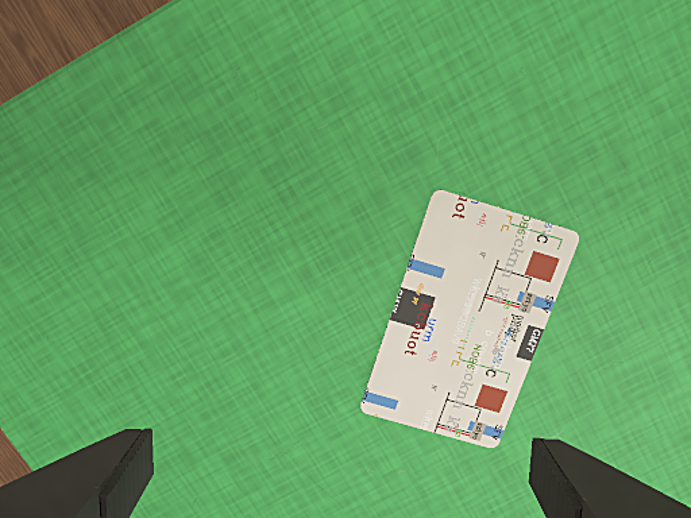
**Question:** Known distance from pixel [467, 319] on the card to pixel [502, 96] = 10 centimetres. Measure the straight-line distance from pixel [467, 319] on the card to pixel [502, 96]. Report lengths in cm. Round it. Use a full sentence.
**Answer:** Pixel [467, 319] on the card and pixel [502, 96] are 10 centimetres apart.

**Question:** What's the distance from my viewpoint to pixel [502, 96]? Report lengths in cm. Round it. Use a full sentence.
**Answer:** The camera is separated from pixel [502, 96] by 28 centimetres.

